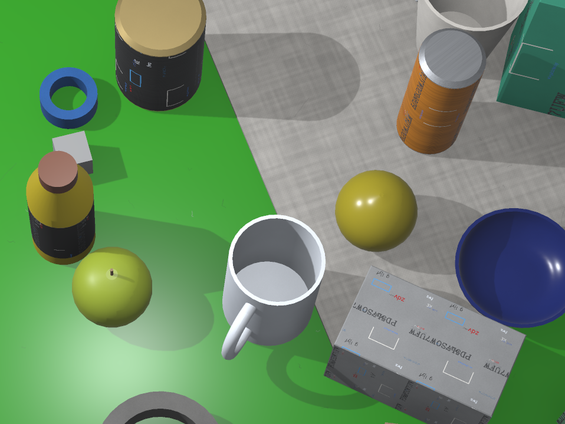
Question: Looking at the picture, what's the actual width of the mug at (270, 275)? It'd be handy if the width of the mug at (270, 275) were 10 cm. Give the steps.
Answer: Distance from the camera ~ 136.4 cm
Edges: (225, 283), (316, 296)
Size in the image = sqrt((316 - 225)**2 + (296 - 283)**2) = 92 px
Focal length ~ 1780 px
Real size = distance from the camera * size in the image / focal length = 136.4 * 92 / 1780 = 7.0 cm
